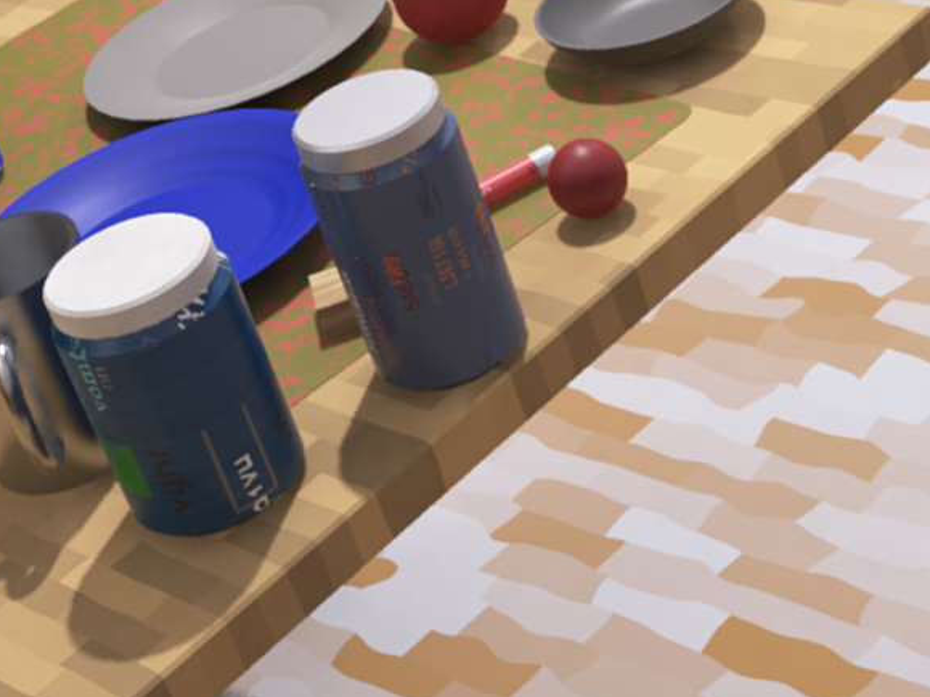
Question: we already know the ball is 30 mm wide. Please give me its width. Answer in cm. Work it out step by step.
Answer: Real size ≈ 3.0 cm, as given
So the width is 3.0 cm.
